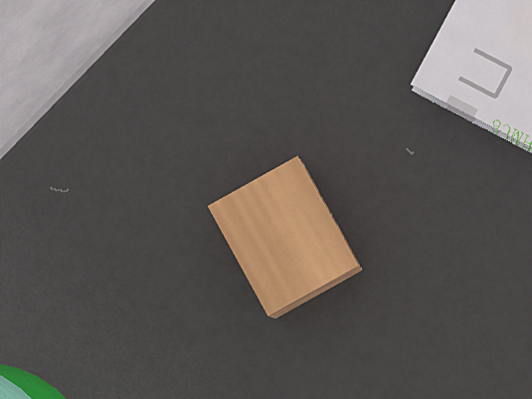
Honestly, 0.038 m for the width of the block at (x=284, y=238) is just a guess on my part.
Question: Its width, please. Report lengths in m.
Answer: 0.031 m

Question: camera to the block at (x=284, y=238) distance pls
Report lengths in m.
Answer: 0.486 m

